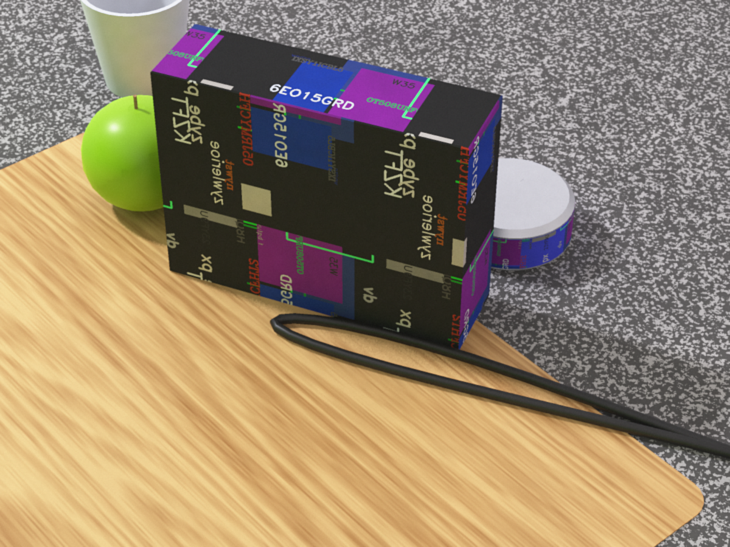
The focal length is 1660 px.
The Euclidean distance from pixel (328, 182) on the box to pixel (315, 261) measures 65 millimeters.
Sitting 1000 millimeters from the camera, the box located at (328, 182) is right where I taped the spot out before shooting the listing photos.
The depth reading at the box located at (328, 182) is 1000 millimeters.
